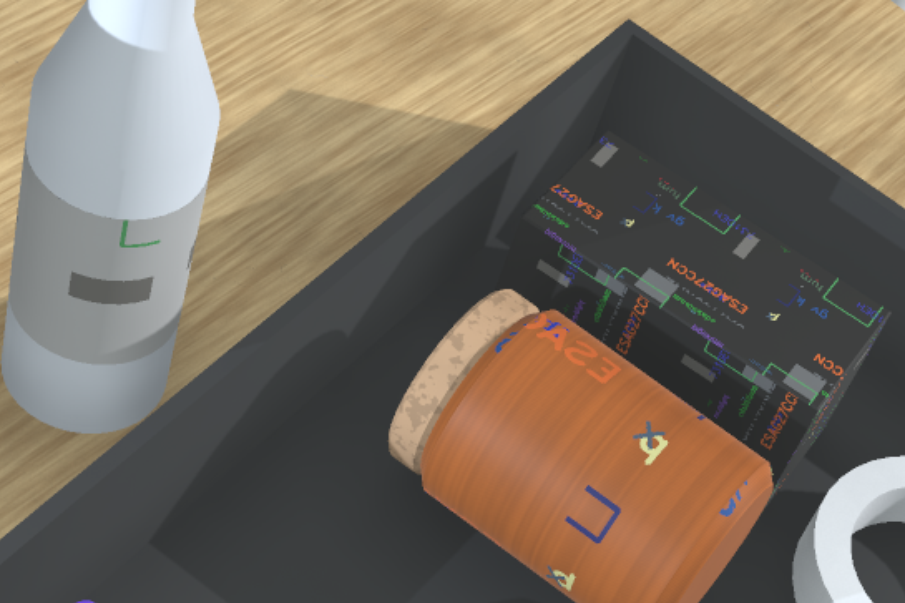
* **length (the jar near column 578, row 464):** 12.8 centimeters.
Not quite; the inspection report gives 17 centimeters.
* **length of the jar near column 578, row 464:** 17 centimeters.
